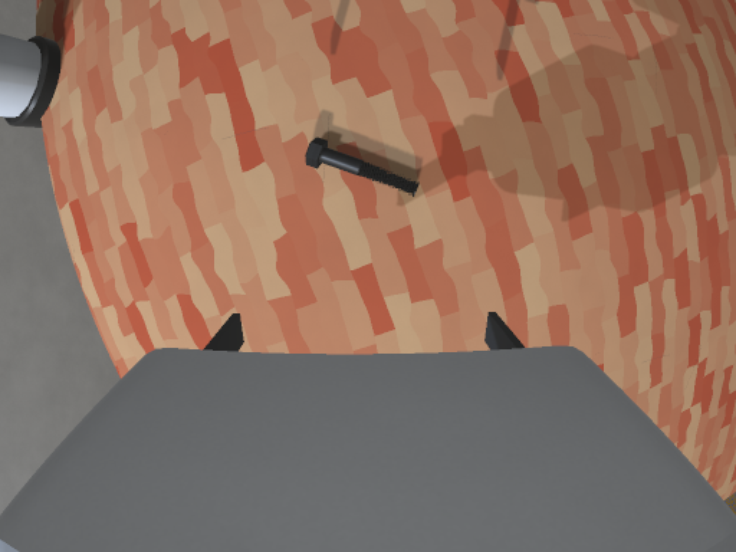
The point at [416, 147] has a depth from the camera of 0.206 m.
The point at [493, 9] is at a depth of 0.18 m.
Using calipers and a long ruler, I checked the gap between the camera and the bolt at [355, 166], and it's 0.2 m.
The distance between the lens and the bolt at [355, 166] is 0.2 m.
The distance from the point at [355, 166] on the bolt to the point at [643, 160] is 0.198 m.
